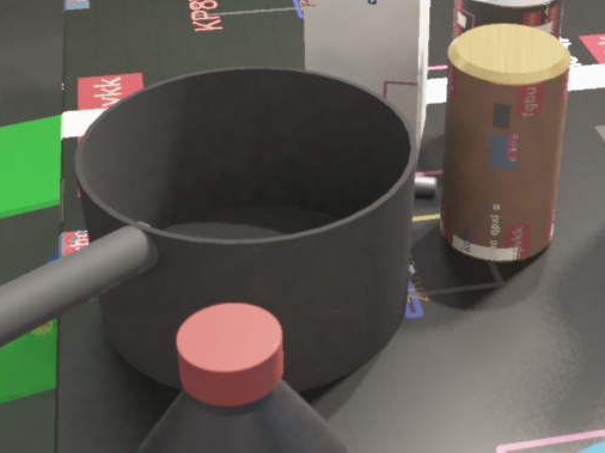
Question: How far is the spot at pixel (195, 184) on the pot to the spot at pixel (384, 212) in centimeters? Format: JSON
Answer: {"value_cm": 17.3}

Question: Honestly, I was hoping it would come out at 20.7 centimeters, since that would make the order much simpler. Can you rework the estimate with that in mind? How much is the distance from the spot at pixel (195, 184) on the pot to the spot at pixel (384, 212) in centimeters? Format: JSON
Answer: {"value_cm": 17.3}

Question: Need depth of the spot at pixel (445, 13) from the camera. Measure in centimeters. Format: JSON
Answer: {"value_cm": 95.1}

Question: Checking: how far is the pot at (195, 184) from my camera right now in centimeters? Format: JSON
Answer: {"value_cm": 70.8}

